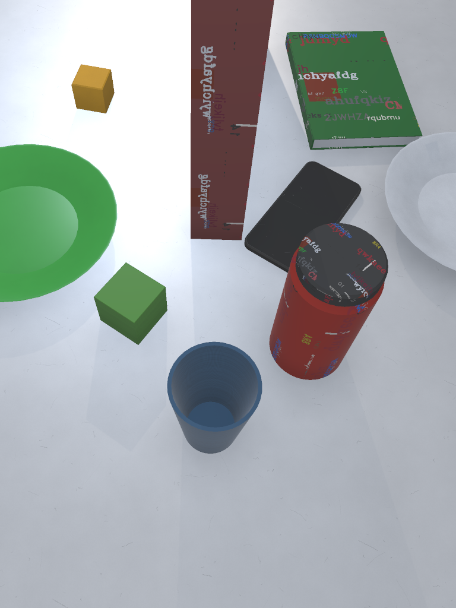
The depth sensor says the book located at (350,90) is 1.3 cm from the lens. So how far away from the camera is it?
About 68.7 cm, going by the photo. Is 1.3 cm a typo?

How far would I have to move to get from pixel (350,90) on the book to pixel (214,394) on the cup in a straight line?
About 42.6 cm apart.

